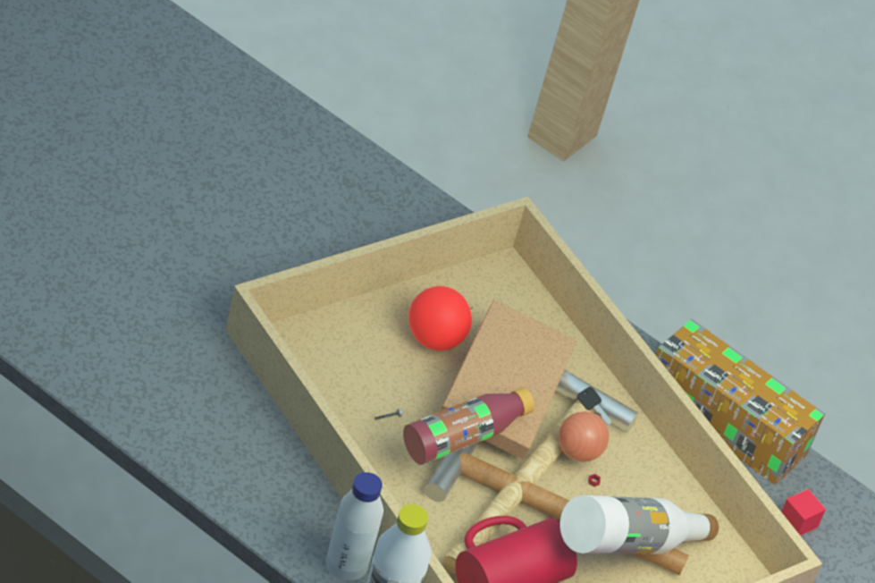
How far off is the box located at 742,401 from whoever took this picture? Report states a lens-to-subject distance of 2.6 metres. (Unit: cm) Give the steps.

Depth ~ 260.0 cm (given)
There's nothing to calculate: the depth is 260.0 cm.
